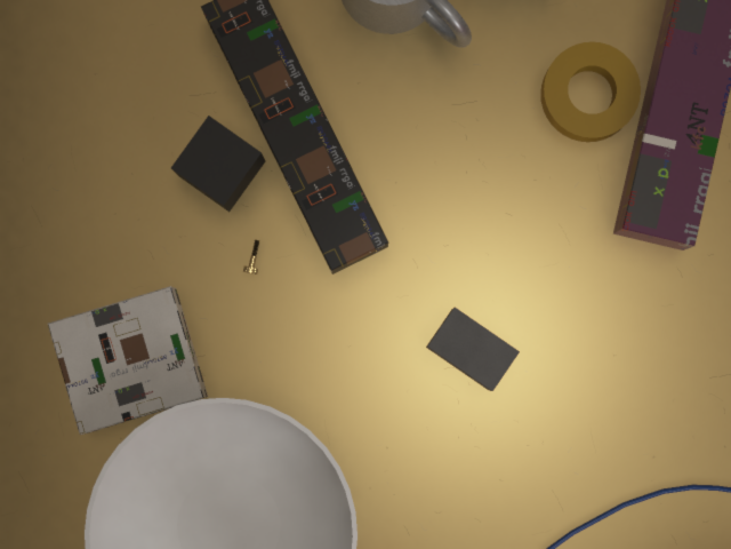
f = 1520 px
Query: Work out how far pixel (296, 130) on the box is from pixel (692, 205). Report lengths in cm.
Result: 25.8 cm.
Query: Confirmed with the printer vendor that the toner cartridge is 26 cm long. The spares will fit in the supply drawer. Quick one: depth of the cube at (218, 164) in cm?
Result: 97.2 cm.
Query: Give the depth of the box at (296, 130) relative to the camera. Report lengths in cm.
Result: 97.6 cm.
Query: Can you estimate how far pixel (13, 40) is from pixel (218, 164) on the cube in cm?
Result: 17.2 cm.
